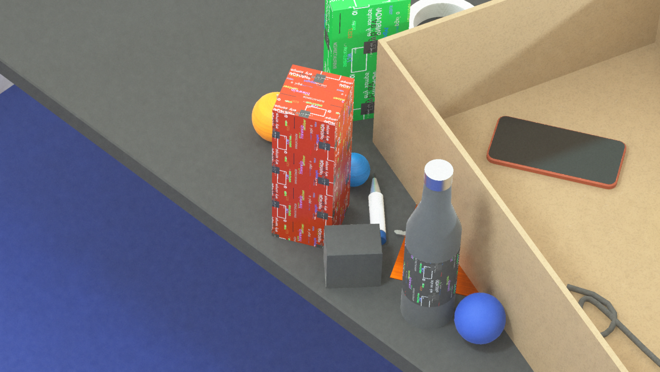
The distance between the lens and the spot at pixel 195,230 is 339 cm.
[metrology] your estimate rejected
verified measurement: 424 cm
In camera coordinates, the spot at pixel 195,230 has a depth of 424 cm.
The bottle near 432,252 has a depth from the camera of 301 cm.
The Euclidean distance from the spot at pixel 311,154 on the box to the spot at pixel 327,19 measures 26 cm.
